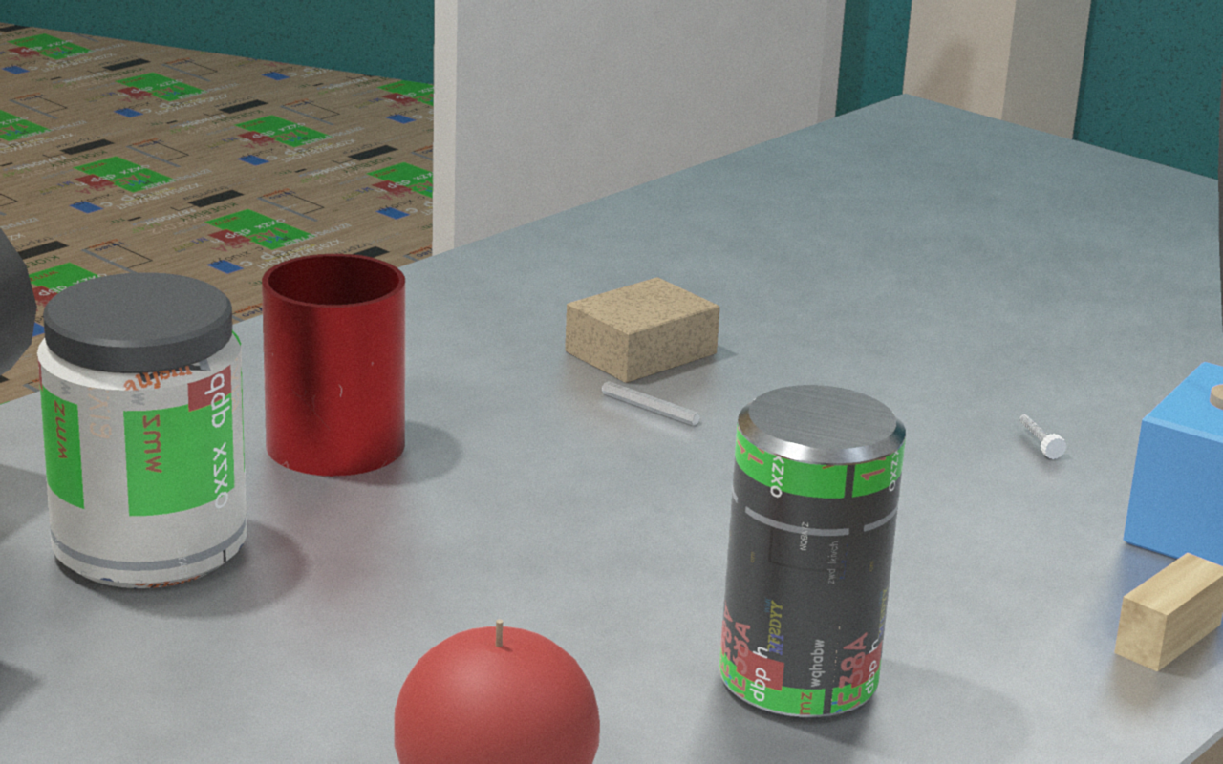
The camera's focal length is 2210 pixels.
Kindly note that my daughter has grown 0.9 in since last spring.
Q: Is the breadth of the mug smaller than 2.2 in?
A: nope
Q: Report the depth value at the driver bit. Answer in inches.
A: around 45.1 in
